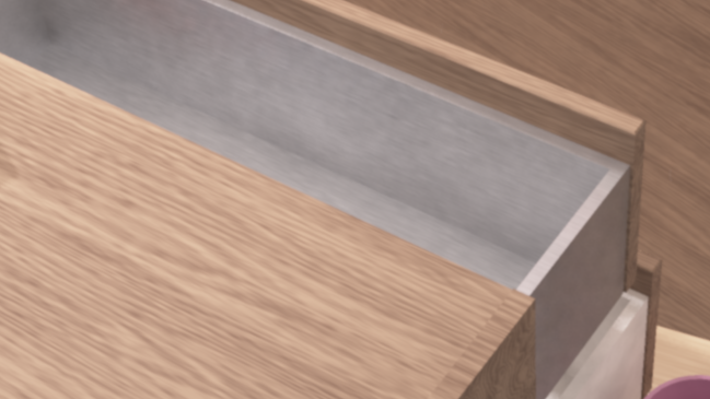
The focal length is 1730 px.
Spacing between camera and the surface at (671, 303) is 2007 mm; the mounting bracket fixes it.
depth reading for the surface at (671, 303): 2007 mm
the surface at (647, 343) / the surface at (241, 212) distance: 343 mm
